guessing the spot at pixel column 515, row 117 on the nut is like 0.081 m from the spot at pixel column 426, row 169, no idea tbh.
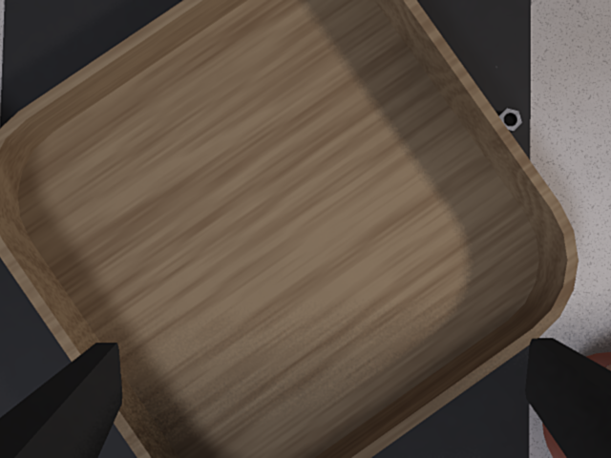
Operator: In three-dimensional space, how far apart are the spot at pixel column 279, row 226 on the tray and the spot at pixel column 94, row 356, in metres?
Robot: 0.228 m.
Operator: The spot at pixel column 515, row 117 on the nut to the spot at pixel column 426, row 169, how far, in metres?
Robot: 0.065 m.
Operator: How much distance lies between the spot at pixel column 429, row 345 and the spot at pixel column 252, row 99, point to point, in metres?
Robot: 0.189 m.
